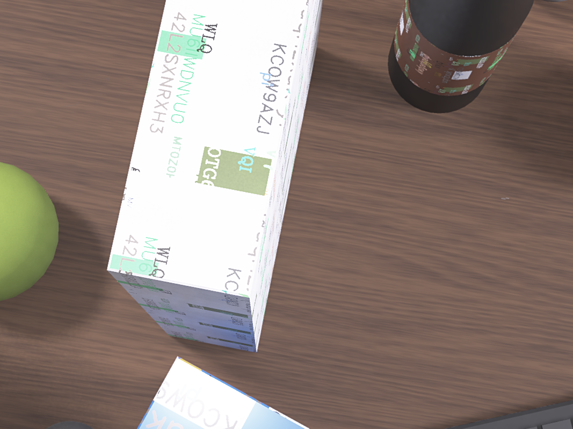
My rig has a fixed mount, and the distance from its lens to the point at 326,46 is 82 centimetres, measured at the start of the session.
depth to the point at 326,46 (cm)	82
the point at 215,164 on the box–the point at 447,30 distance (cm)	22.1
